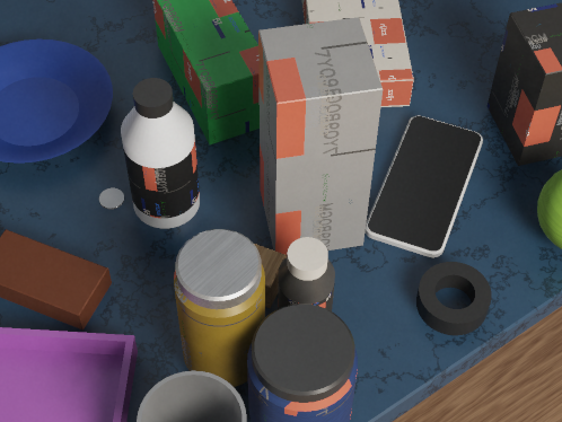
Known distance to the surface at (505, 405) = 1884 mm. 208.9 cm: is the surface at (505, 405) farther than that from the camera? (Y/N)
N
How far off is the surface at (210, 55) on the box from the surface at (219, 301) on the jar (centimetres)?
32.8
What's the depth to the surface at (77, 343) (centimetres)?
94.9
